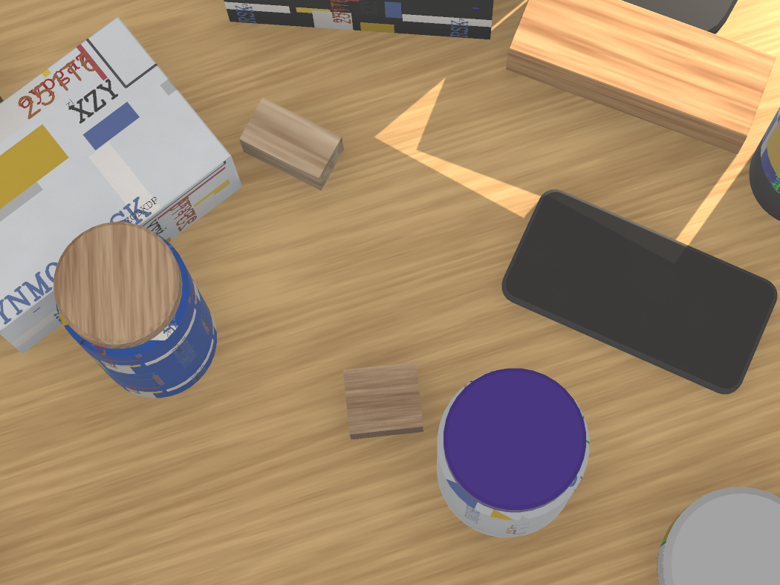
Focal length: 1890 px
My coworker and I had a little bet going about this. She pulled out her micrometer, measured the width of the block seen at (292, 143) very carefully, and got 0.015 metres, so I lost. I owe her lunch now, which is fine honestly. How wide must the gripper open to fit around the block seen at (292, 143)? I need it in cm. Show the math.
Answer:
Physical size: about 1.5 cm (from the question)
So the width is 1.5 cm.
